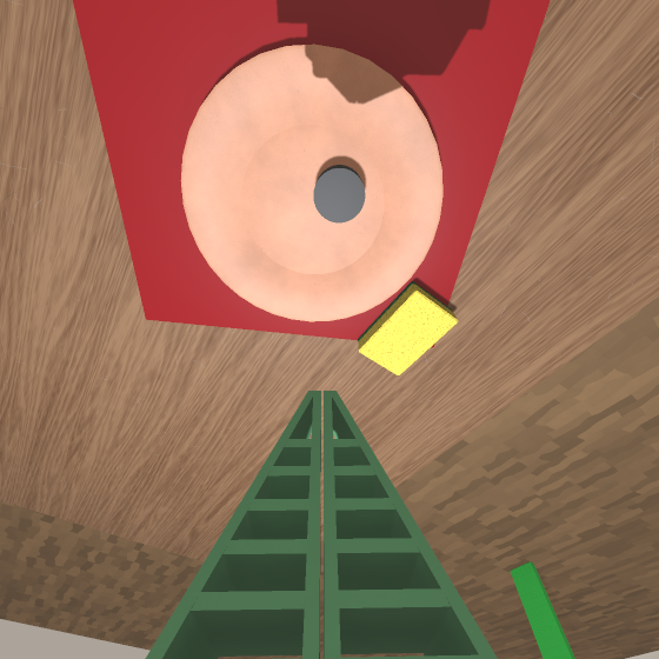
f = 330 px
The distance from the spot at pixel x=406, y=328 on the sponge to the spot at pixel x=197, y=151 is 28 cm.
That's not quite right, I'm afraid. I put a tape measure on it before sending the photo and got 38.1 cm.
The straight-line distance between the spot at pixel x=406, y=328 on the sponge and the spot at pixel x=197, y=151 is 38.1 cm.
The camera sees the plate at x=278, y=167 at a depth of 43.7 cm.
